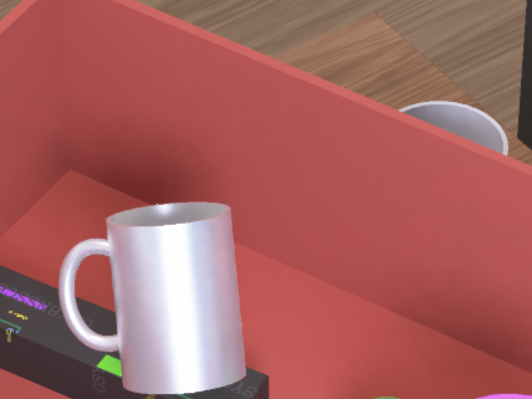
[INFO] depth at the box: 221 cm
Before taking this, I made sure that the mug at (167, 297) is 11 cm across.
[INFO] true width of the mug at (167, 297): 11 cm
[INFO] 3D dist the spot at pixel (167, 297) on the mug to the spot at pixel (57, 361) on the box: 13 cm
